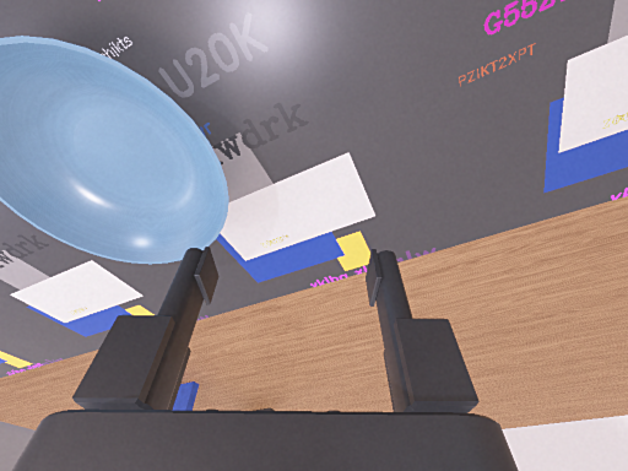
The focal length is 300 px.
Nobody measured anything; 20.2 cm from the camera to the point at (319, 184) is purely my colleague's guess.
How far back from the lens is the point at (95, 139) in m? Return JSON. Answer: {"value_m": 0.232}
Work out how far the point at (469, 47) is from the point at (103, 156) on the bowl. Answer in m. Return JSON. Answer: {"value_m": 0.285}
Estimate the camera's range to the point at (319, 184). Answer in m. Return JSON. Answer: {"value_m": 0.265}
